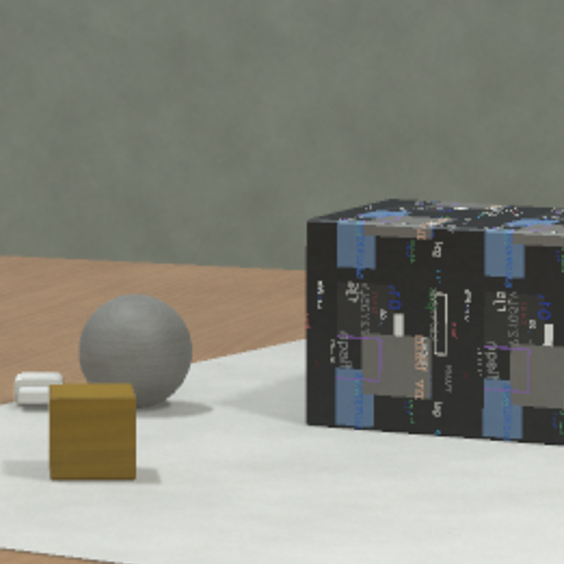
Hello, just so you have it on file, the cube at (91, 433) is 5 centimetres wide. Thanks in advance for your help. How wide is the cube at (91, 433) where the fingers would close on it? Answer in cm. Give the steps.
True size = 5.0 cm (your figure)
Answer: 5.0 cm
